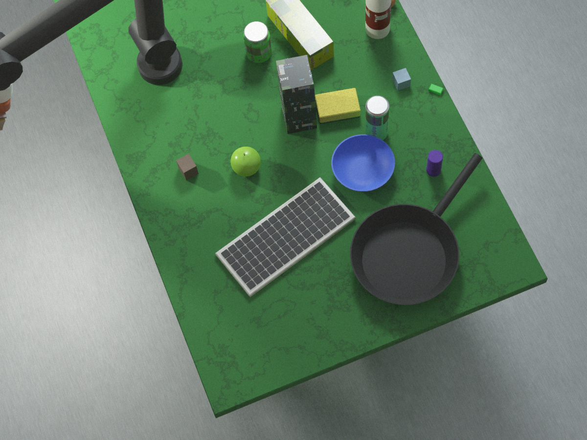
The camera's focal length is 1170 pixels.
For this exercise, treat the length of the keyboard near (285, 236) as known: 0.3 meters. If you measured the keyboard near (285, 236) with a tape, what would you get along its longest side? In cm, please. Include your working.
Physical size ≈ 30.0 cm (as stated)
There's nothing to calculate: the length is 30.0 cm.
